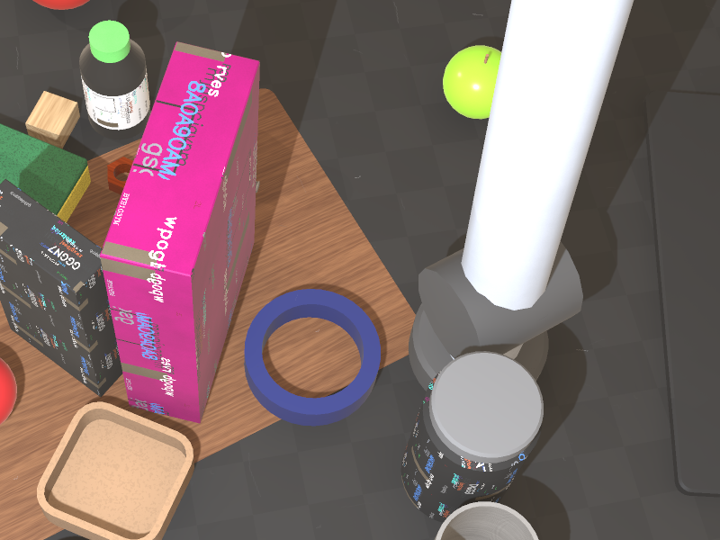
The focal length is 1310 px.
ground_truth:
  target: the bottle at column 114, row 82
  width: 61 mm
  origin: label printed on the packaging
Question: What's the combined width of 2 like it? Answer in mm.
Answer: Going by the figure you gave, it's 122 mm.

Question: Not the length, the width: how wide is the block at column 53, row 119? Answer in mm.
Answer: 42 mm wide.

